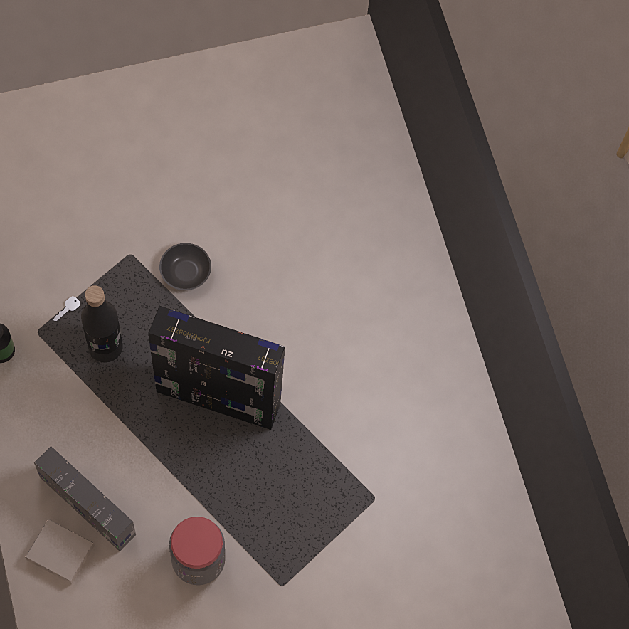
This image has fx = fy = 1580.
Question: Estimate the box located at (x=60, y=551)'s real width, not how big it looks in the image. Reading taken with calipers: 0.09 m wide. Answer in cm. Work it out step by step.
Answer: Actual size ≈ 9.0 cm (your figure)
There's nothing to calculate: the width is 9.0 cm.
